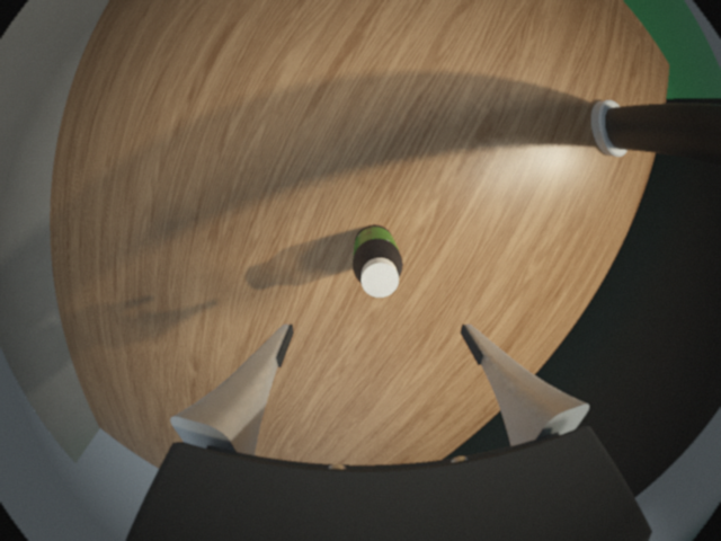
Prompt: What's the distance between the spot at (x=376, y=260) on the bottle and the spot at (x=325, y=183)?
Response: about 13.3 cm

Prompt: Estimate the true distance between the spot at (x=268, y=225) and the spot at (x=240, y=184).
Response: about 6.4 cm

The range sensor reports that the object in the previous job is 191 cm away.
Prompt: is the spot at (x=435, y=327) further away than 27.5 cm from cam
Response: yes

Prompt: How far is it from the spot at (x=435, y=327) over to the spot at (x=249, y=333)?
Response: about 27.4 cm

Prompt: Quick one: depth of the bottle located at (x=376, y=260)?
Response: about 21.6 cm

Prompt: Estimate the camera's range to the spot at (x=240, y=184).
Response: about 29.2 cm

